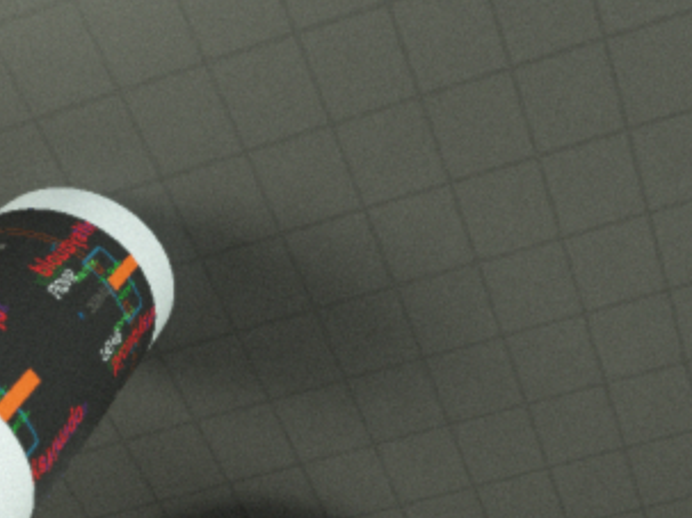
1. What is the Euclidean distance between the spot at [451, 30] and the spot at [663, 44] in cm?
5cm
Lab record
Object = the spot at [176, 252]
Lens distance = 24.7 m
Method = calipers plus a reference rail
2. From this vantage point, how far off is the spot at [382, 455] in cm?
26.5cm
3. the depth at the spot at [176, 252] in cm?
Roughly 24.7cm. The 24.7 m figure must have the wrong number or unit.
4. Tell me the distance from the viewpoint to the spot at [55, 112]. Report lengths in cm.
23.6cm
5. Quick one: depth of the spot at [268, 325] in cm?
25.2cm
